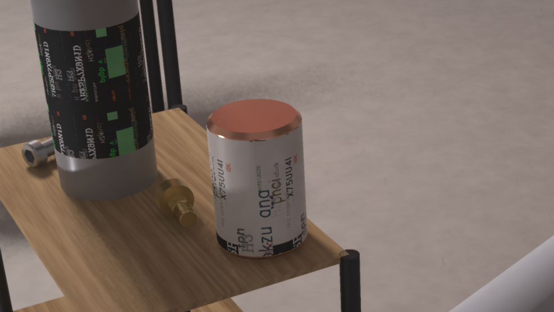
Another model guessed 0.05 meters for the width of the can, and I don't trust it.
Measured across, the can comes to 0.07 meters.
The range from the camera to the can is 0.86 meters.
